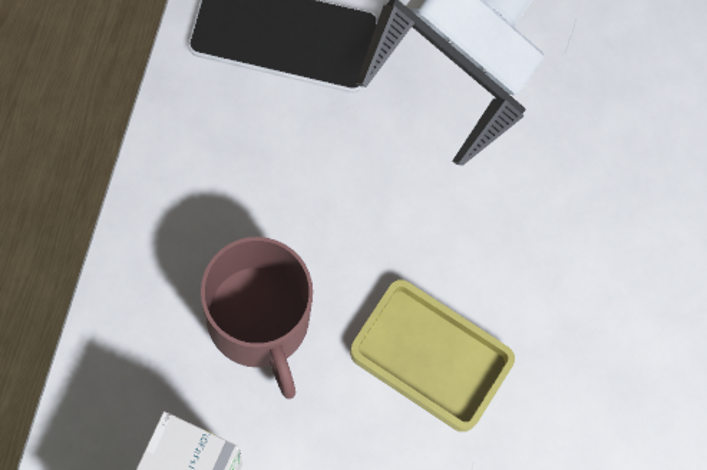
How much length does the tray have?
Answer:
0.12 m
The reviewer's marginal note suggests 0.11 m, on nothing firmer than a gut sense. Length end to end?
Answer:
0.12 m
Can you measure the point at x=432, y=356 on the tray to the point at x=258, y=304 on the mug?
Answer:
0.15 m
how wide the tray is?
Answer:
0.08 m
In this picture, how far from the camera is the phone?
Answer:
1.31 m
